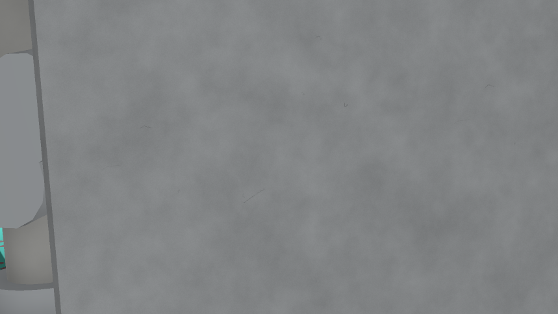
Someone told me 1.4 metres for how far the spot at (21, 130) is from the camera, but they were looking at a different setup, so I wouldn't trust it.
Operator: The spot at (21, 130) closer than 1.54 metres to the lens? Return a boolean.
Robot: true
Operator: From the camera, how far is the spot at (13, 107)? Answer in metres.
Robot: 1.29 metres
